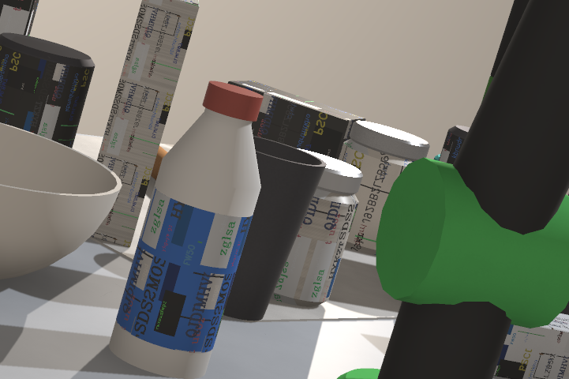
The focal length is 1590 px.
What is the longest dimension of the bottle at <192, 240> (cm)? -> 15.6 cm
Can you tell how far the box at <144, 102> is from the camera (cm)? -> 107.2 cm
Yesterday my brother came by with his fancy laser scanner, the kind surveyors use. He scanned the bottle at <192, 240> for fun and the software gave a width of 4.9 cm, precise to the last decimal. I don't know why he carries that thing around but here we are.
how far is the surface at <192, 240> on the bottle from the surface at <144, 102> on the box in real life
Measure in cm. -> 23.7 cm
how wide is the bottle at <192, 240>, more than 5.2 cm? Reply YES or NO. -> NO
